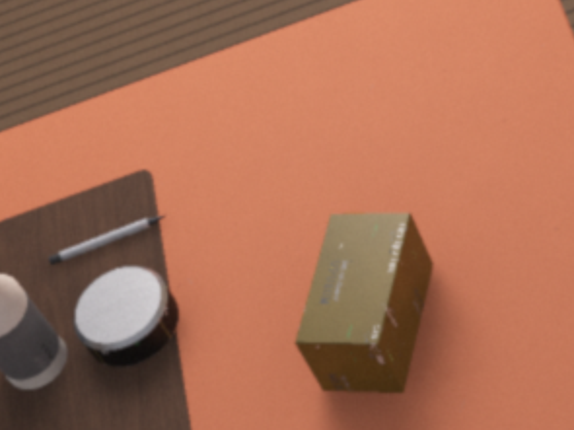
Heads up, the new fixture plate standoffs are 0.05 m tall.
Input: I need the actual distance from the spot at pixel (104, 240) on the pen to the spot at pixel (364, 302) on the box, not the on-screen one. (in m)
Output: 0.32 m
